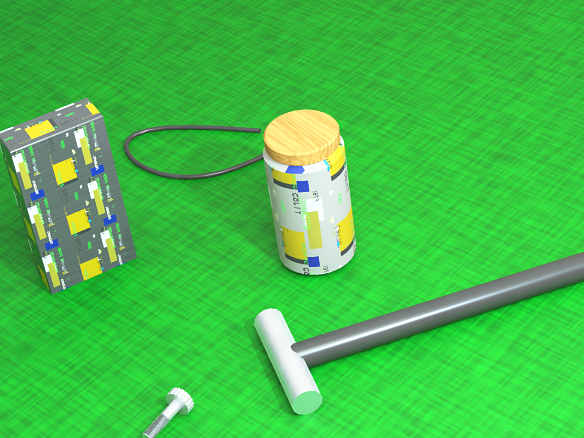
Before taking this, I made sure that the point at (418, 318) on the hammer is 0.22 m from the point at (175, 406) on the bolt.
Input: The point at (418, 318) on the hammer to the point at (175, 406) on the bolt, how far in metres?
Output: 0.22 m
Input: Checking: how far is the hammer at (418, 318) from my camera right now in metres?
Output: 1.27 m
